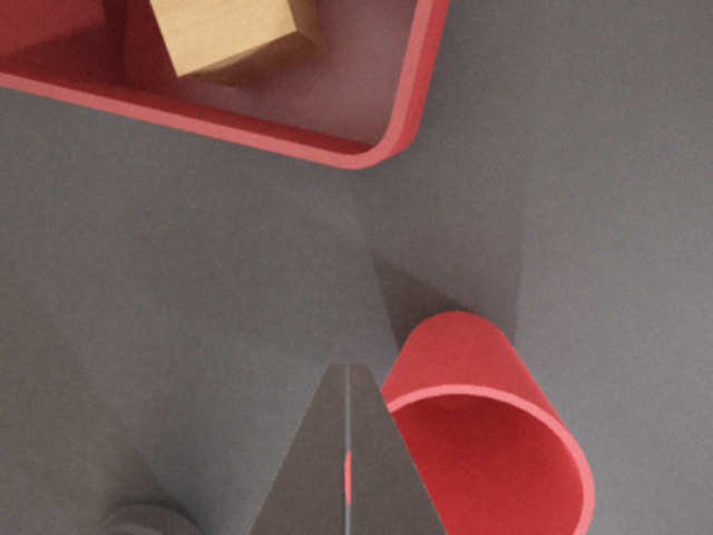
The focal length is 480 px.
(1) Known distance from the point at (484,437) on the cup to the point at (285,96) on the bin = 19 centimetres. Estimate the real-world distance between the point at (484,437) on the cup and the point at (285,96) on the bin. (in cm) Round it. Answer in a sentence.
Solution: The direct distance between the point at (484,437) on the cup and the point at (285,96) on the bin works out to 19 centimetres.
